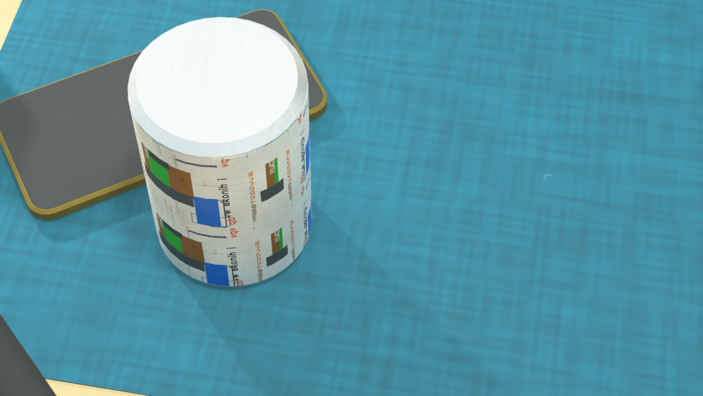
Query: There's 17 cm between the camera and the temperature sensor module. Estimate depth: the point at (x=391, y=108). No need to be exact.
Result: approx. 65 cm
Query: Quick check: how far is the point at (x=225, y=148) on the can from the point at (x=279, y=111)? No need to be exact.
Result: approx. 3 cm
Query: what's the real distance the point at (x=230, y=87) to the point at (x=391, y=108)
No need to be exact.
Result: approx. 15 cm
